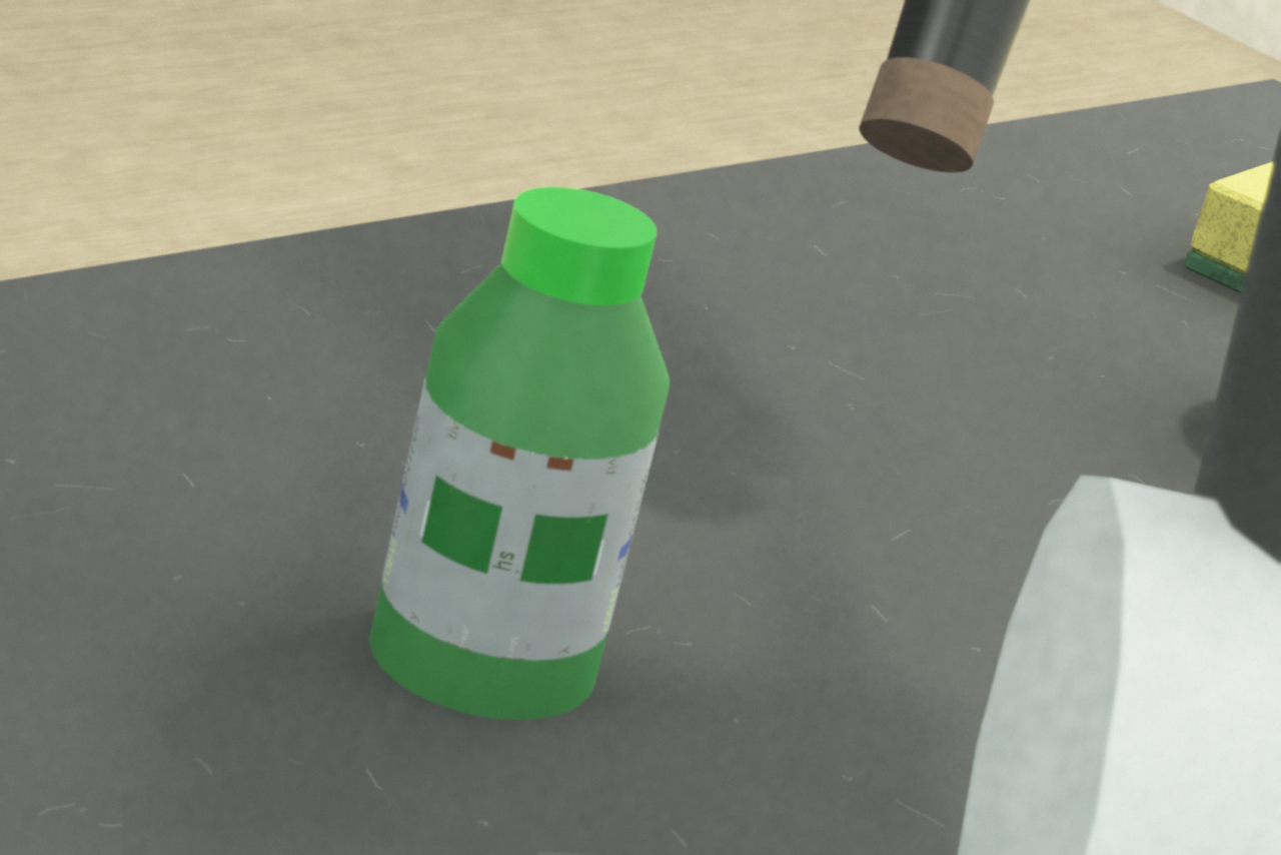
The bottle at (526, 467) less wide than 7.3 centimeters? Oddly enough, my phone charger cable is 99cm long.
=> yes
